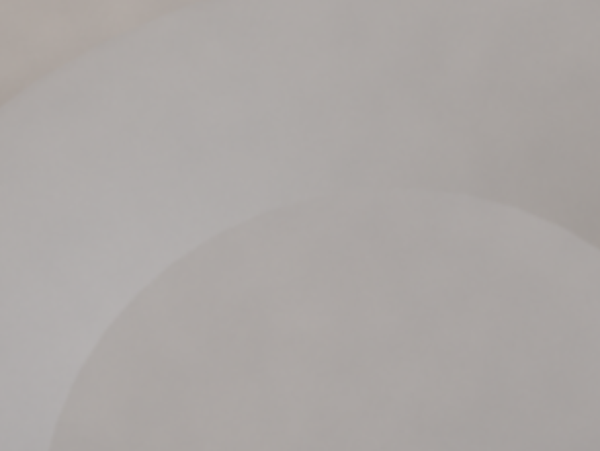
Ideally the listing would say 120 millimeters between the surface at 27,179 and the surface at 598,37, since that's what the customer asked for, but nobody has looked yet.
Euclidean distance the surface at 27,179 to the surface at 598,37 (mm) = 86
